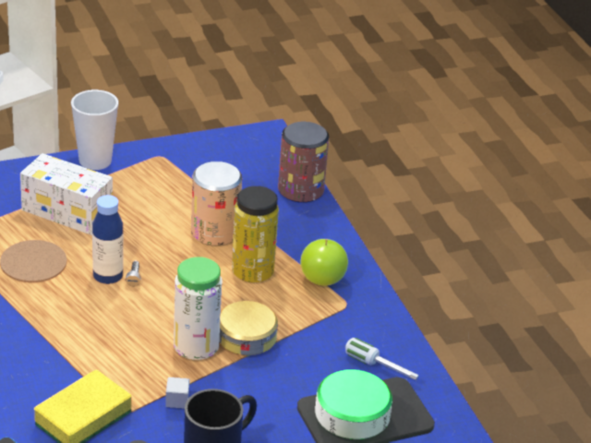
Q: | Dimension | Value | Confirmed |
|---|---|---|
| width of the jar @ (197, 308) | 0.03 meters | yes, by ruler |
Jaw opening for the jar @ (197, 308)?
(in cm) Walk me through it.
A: Actual size = 3.0 cm (as stated)
There's nothing to calculate: the width is 3.0 cm.
